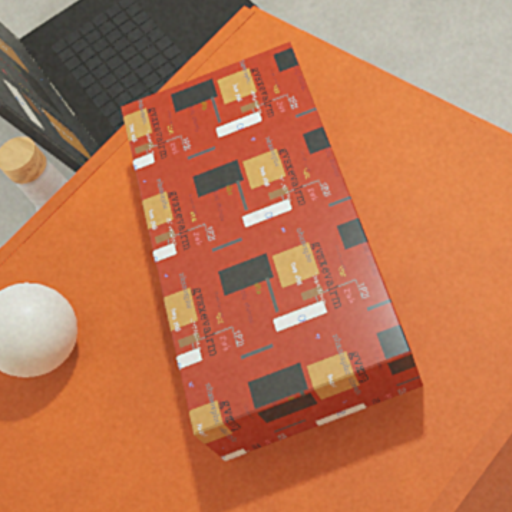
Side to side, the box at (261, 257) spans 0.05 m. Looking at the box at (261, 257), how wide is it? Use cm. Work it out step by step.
Actual span ~ 5.0 cm (from the question)
Answer: 5.0 cm
